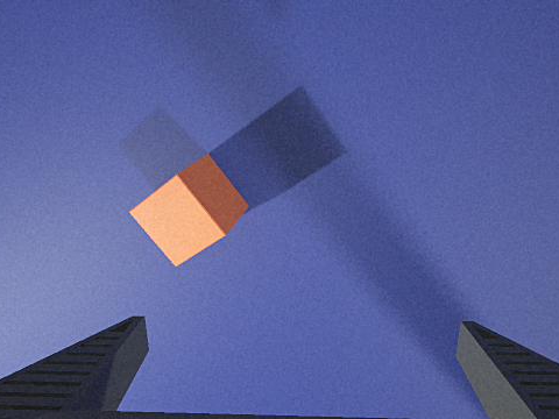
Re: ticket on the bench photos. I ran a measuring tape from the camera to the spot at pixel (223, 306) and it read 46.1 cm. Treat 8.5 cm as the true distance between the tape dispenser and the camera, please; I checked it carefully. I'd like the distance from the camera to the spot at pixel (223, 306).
The depth at the spot at pixel (223, 306) is 46.1 cm.
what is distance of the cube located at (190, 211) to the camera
The cube located at (190, 211) has a depth from the camera of 33.8 cm.
